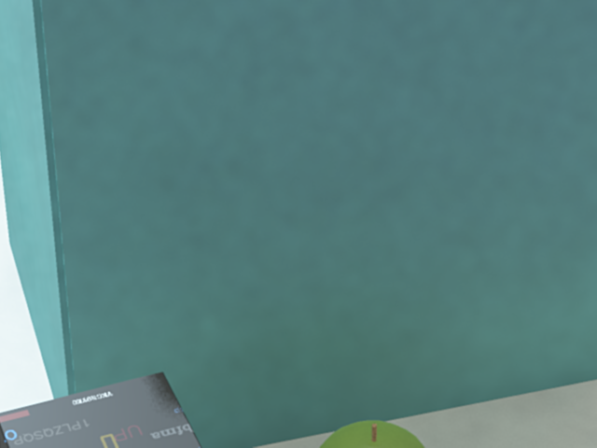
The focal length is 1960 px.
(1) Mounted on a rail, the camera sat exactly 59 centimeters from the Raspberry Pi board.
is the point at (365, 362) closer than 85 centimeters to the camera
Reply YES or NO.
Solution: NO
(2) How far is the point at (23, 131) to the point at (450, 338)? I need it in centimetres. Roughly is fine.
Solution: Just about 25 centimeters.
